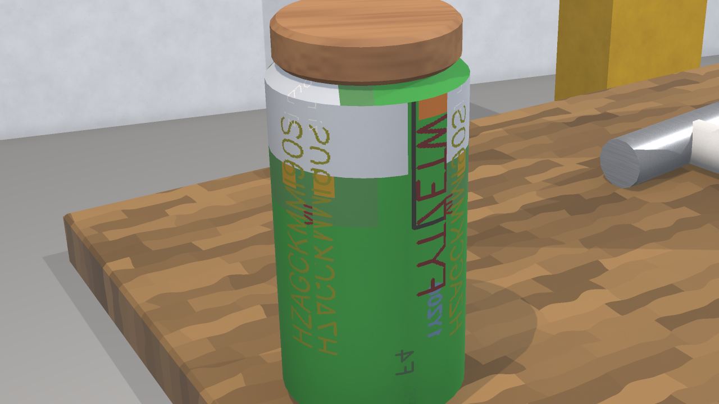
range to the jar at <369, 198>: 35.5 cm
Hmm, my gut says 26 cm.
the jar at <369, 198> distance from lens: 35.5 cm
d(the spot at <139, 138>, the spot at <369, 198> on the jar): 251.9 cm
